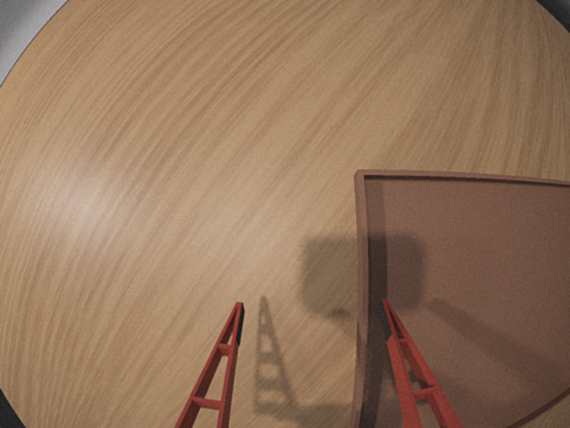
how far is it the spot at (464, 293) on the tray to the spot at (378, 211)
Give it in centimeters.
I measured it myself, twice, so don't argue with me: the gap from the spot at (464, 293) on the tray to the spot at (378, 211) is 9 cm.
9 cm

